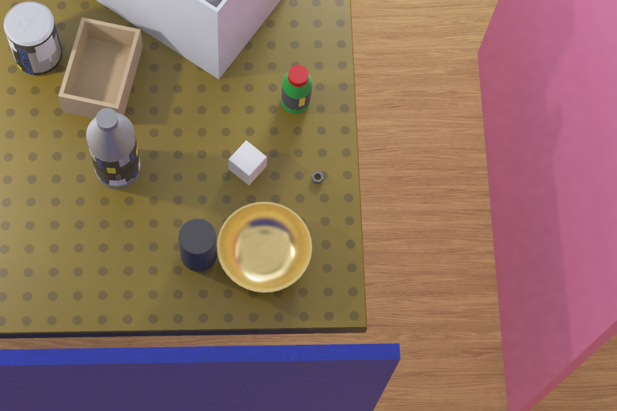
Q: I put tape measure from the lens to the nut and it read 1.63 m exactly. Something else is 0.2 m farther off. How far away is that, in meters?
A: 1.83 m
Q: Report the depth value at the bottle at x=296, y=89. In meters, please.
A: 1.6 m
